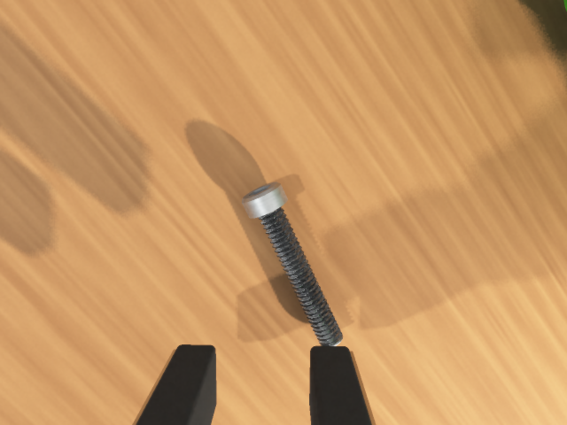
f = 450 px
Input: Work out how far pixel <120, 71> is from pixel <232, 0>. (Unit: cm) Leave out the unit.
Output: 3.7
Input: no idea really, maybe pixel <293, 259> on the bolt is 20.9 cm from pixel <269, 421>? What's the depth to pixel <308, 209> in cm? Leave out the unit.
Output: 14
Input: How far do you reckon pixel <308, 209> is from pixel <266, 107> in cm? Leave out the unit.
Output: 3.3
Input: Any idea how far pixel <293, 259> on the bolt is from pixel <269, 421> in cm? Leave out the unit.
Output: 5.9
